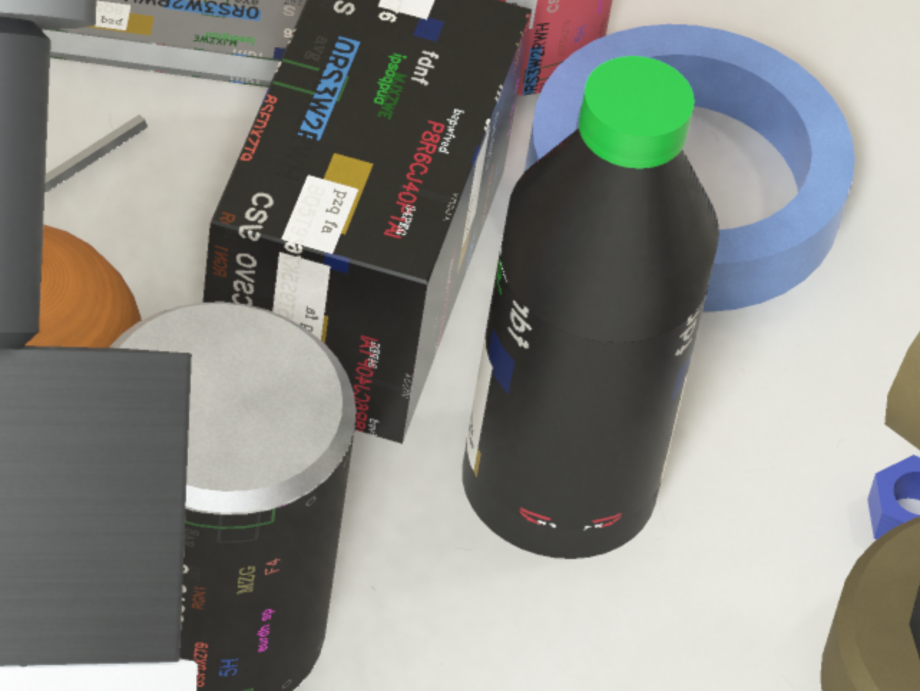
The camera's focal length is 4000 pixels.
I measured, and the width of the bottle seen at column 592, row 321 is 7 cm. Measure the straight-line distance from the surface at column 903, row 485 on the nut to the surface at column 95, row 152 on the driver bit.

32.9 cm

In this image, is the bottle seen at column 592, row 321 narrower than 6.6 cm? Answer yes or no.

No

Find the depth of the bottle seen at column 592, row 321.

133.1 cm

